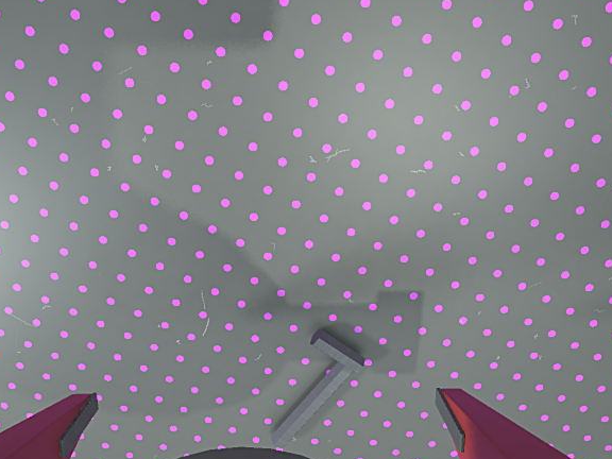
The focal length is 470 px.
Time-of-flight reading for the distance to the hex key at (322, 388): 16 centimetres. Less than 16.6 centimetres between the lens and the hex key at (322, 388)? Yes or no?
Yes
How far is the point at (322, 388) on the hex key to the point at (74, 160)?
10.8 centimetres
